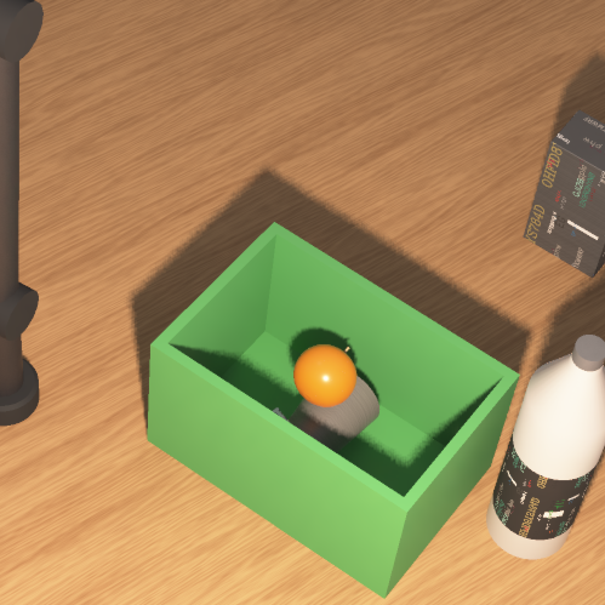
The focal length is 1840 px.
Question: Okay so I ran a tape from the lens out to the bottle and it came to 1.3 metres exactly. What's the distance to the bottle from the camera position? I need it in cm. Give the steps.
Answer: Distance ≈ 130.0 cm (as stated)
No estimate is needed, so the answer is 130.0 cm.
